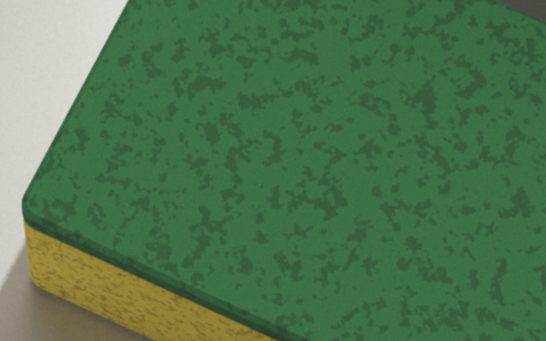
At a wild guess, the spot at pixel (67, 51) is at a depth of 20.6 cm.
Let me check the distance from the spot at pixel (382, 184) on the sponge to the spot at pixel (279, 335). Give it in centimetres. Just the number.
3.2

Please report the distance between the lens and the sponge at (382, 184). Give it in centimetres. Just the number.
76.2

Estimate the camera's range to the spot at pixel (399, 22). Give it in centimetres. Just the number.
77.3

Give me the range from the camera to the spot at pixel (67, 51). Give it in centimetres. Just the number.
81.1

